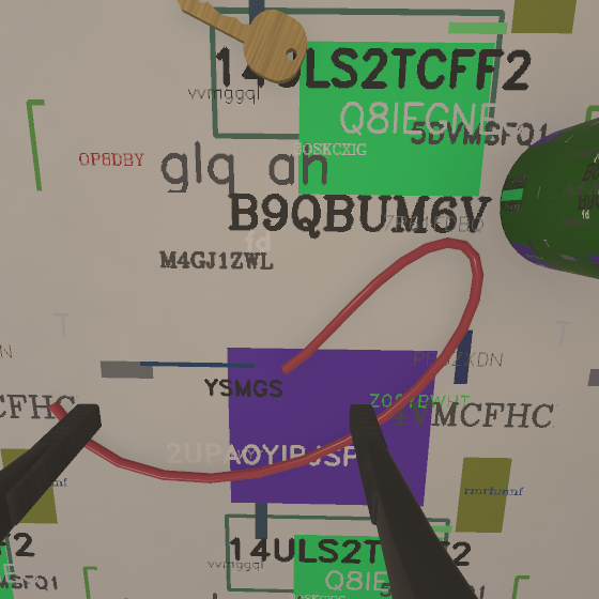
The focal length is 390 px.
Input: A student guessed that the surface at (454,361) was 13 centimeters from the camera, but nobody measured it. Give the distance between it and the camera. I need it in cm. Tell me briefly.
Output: About 17.1 cm from the camera.
